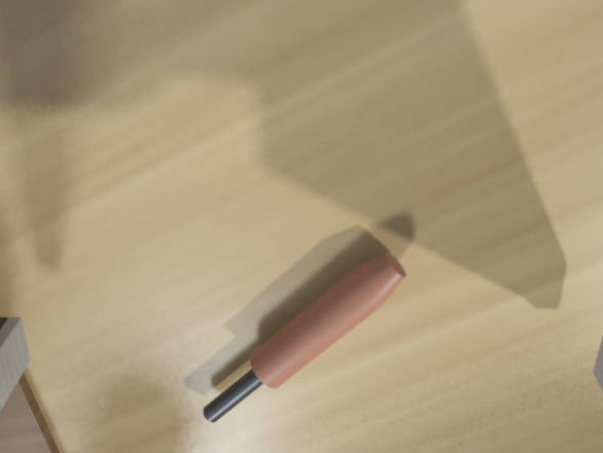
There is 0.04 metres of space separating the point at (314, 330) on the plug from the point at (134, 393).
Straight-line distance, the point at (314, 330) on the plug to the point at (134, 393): 0.04 metres.
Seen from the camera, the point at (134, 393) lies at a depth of 0.123 metres.
